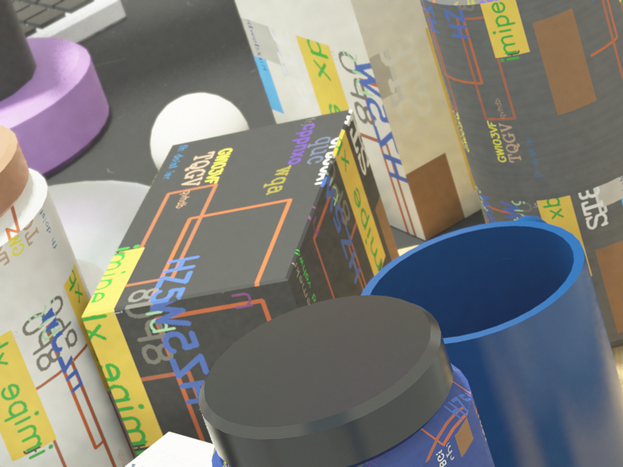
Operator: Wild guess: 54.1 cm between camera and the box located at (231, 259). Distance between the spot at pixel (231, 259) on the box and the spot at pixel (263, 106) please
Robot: Around 31.3 cm.
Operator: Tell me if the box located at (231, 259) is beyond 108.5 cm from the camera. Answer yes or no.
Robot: No.
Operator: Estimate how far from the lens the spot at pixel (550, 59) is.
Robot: Around 65.6 cm.
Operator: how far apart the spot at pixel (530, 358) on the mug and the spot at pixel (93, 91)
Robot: Around 46.7 cm.
